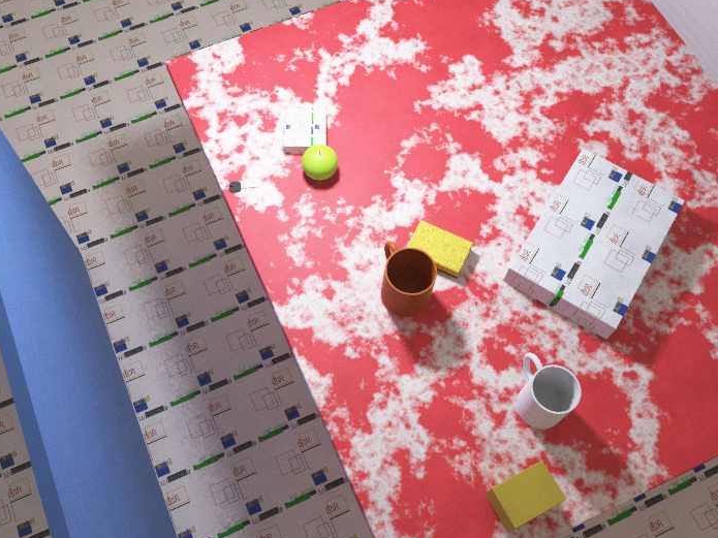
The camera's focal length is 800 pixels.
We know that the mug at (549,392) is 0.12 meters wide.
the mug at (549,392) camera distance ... 1.8 meters
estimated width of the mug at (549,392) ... 0.12 meters
